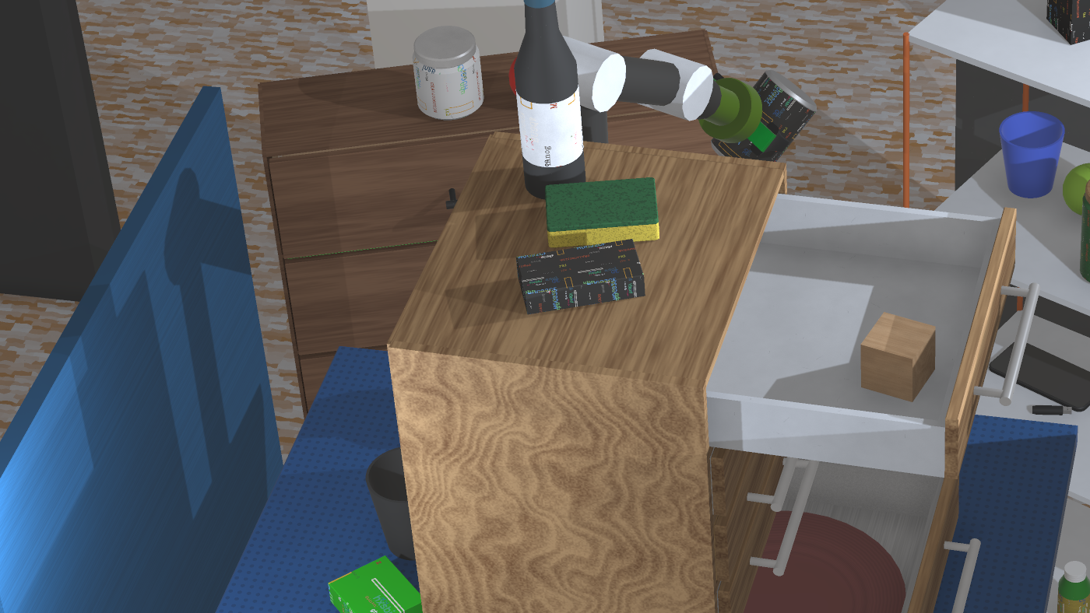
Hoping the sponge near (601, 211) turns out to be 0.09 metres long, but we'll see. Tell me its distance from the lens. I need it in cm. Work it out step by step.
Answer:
Actual size ≈ 10.5 cm
Endpoints: (546, 216), (656, 208)
Size in the image = √((656 − 546)² + (216 − 208)²) = 110 px
Focal length ≈ 3160 px
Distance from the camera = focal length × actual size ÷ size in the image = 3160 × 10.5 ÷ 110 = 301.6 cm
